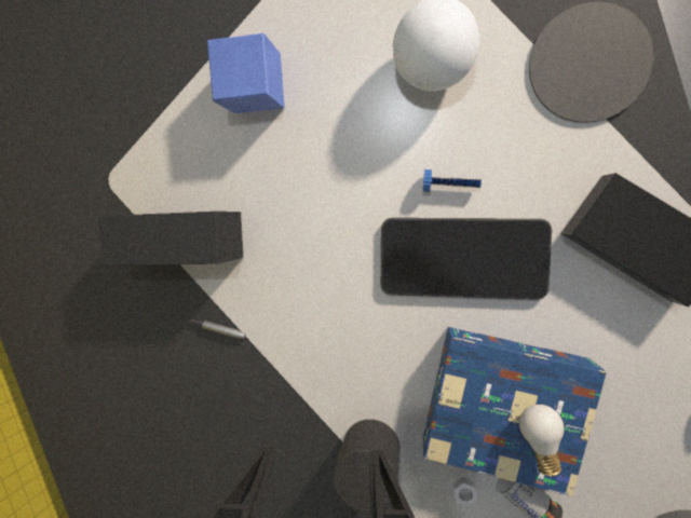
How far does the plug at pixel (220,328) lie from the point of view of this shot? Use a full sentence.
Along the camera's viewing axis, the plug at pixel (220,328) is 16.8 inches out.
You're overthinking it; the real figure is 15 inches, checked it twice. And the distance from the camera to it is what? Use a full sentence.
Seen from the camera, the plug at pixel (220,328) lies at a depth of 15 inches.
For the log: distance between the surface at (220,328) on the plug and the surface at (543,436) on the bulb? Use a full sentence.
In the real scene, the surface at (220,328) on the plug and the surface at (543,436) on the bulb are separated by 10.2 inches, point to point.
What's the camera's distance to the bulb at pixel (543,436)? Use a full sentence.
The depth of the bulb at pixel (543,436) is 11.6 inches.
